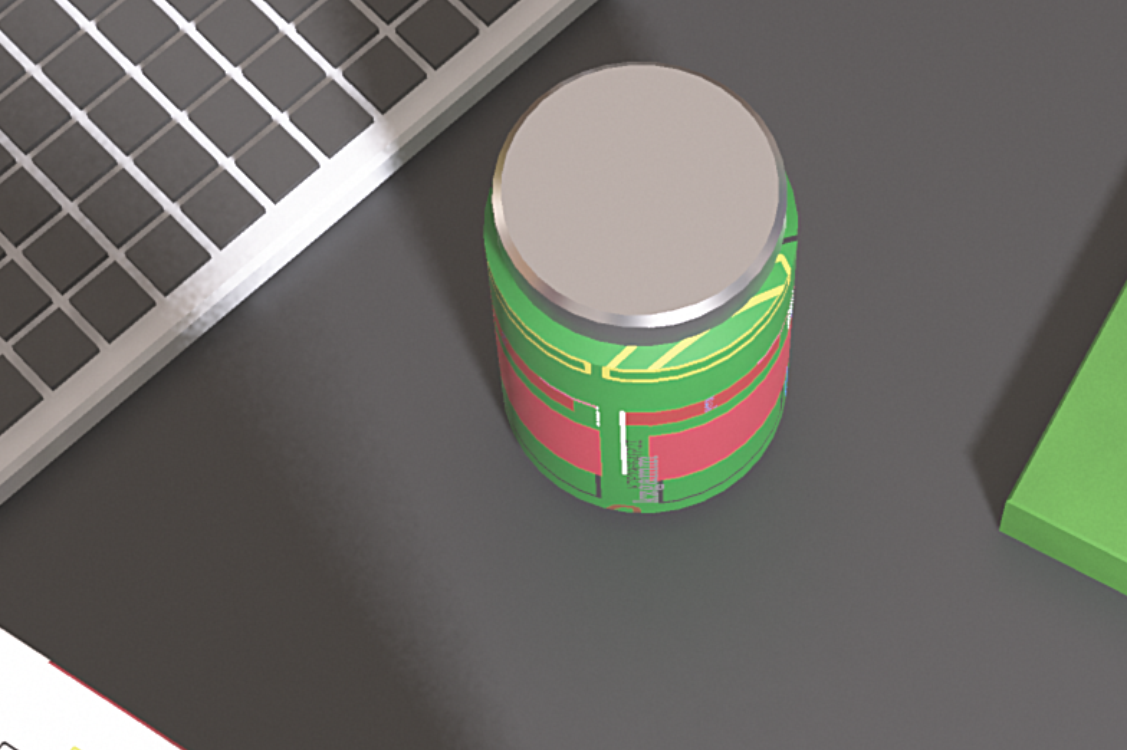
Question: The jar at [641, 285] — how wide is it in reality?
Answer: around 0.07 m

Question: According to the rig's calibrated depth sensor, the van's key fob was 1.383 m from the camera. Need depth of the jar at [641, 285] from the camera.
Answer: around 0.786 m

